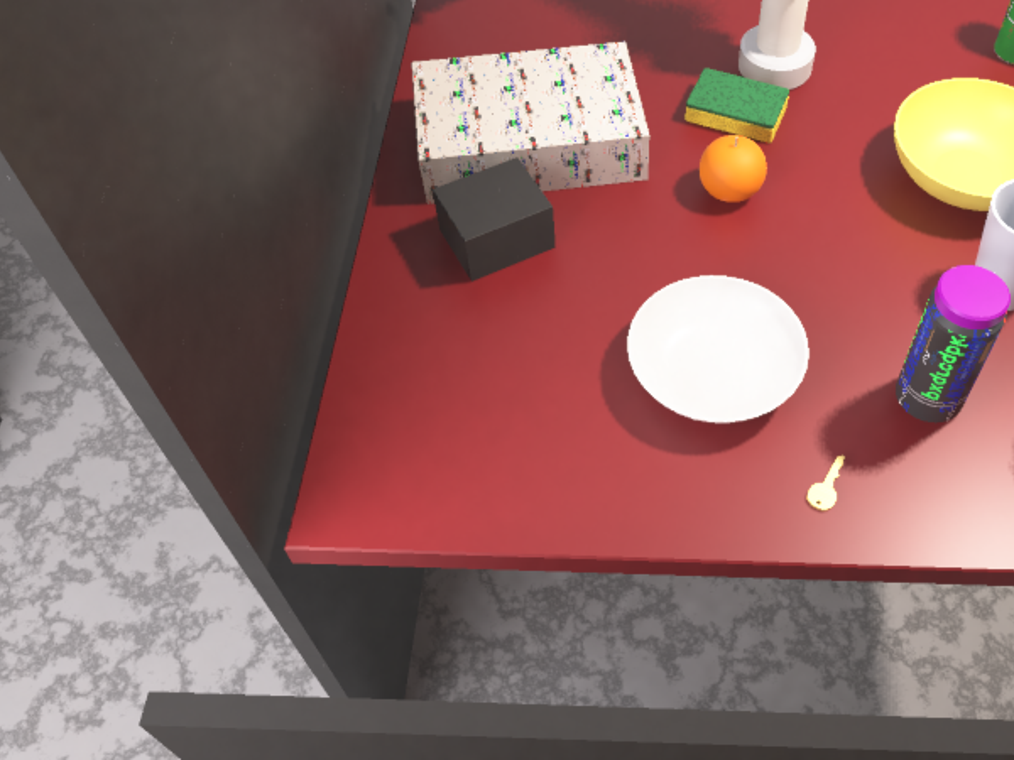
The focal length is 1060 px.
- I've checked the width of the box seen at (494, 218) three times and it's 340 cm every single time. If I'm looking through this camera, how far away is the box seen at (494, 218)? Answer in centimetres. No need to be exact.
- 98 cm
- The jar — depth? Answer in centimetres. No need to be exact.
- 83 cm
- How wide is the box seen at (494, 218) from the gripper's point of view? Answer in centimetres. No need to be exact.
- 340 cm can't be right. It looks like about 10 cm.
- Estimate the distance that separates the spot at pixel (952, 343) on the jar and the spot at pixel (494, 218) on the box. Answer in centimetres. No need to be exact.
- 42 cm
